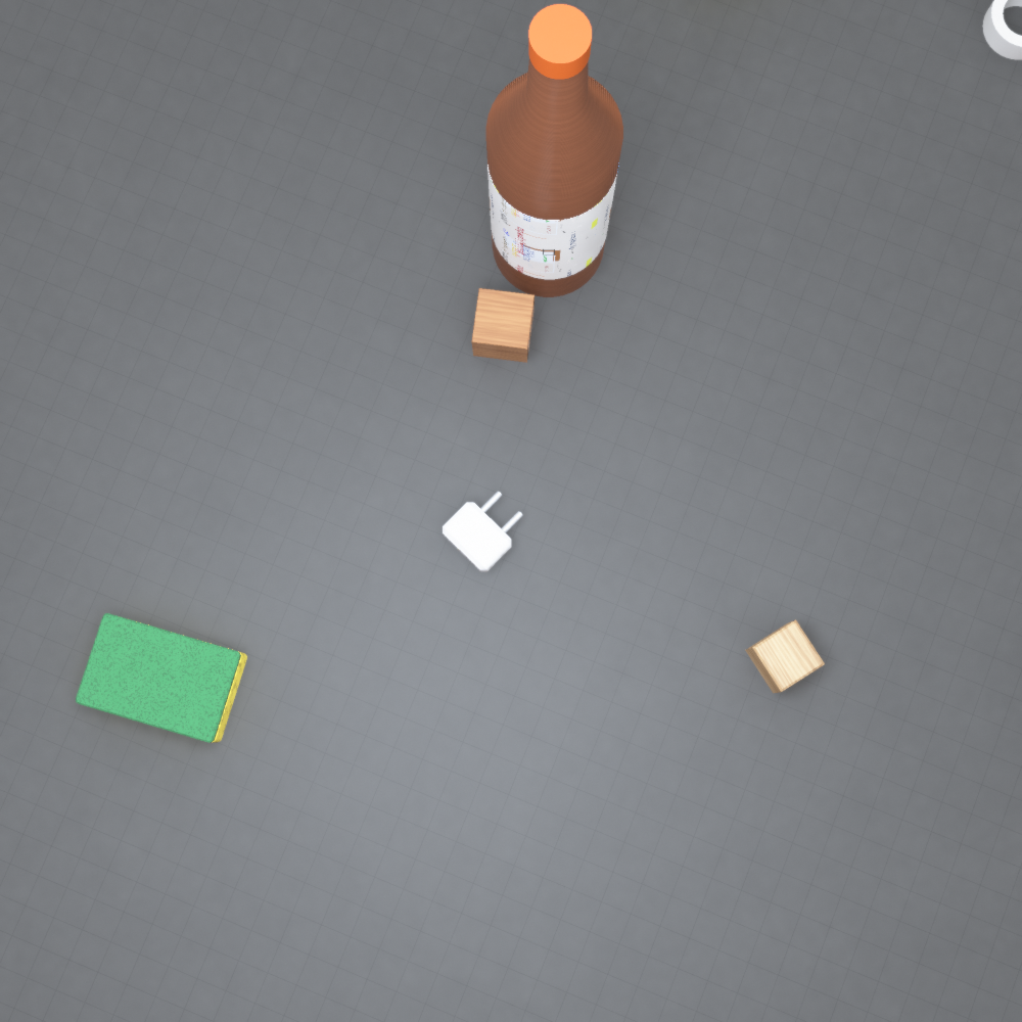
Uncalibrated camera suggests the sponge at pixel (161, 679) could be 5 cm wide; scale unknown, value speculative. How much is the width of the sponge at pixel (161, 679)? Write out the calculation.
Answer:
Distance from the camera: about 92.1 cm
Opposite edges: (147, 724), (174, 633)
Size in the image = sqrt((174 - 147)^2 + (724 - 633)^2) = 95 px
Focal length: about 1460 px
Physical size = distance from the camera * size in the image / focal length = 92.1 * 95 / 1460 = 6.0 cm
